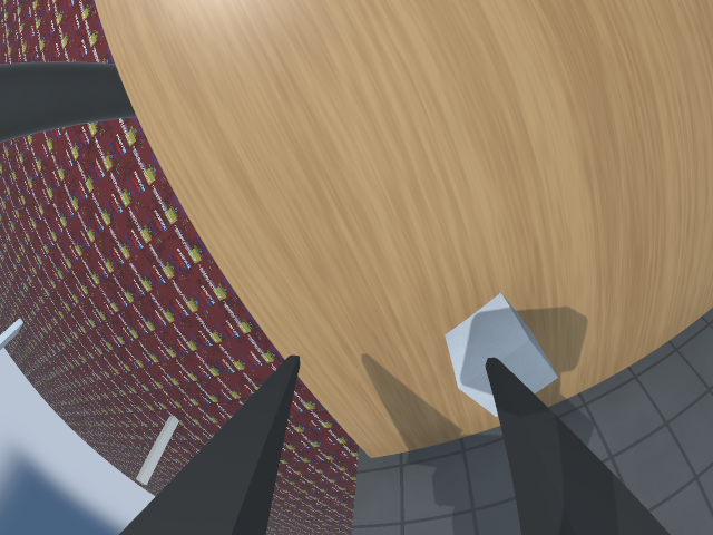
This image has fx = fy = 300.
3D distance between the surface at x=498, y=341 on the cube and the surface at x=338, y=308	7.5 cm
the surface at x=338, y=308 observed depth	14.3 cm
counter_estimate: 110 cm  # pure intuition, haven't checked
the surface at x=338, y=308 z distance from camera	14.3 cm
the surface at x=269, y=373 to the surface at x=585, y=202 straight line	116.3 cm
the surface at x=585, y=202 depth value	11 cm
